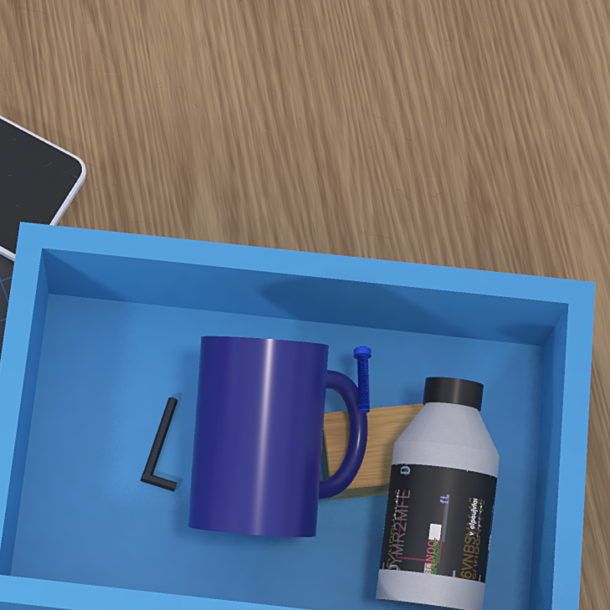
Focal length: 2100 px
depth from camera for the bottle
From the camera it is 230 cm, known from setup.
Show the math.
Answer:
Distance = 230.0 cm (your figure)
No estimate is needed, so the answer is 230.0 cm.
